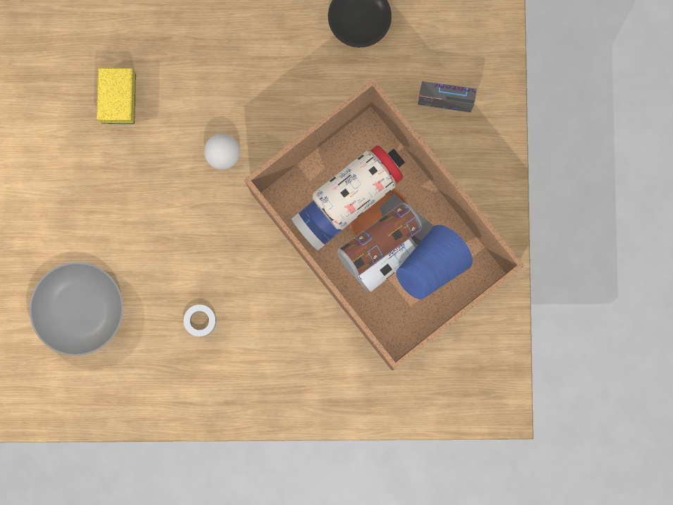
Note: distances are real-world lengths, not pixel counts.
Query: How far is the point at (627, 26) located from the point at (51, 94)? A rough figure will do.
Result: I get 1.4 m.
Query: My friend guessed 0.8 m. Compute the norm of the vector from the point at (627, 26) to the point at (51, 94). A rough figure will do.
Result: They're about 1.4 m apart.
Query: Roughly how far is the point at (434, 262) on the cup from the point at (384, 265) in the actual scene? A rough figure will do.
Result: About 0.1 m.
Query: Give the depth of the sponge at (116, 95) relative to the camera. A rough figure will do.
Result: 2.3 m.
